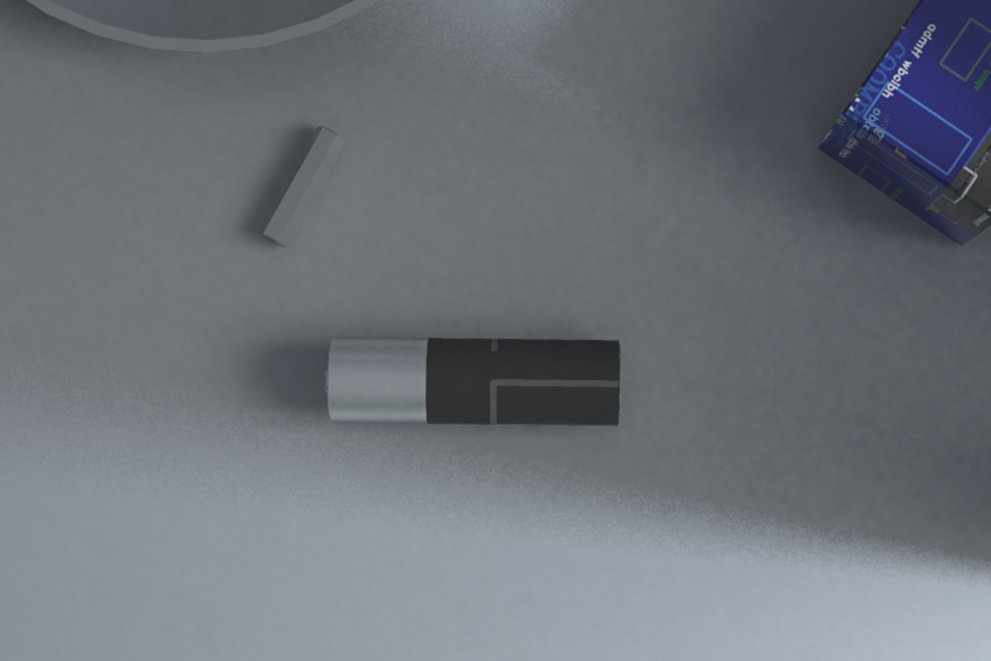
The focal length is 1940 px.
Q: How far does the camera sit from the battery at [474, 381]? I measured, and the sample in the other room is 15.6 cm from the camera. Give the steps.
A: Real span ≈ 2.0 cm
Edges: (472, 424), (473, 339)
Apparent span = √((473 - 472)² + (424 - 339)²) = 85 px
Depth = focal length × real span / apparent span = 1940 × 2.0 / 85 = 45.6 cm
